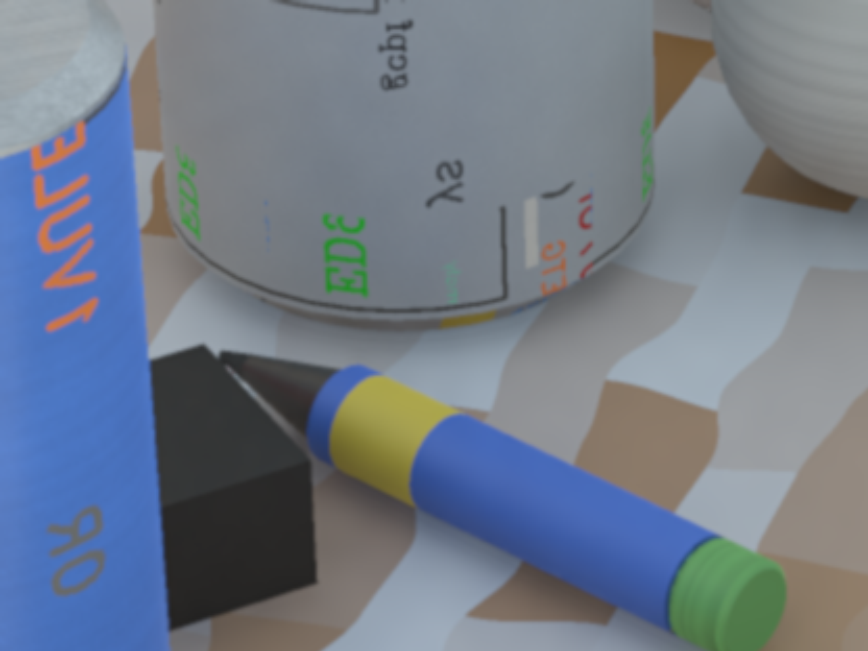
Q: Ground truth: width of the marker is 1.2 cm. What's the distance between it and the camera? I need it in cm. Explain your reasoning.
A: True span = 1.2 cm (from the question)
Opposite edges: (476, 535), (521, 441)
Apparent span = sqrt((521 - 476)**2 + (535 - 441)**2) = 104 px
Focal length ~ 5530 px
Distance from the camera = focal length * true span / apparent span = 5530 * 1.2 / 104 = 63.8 cm
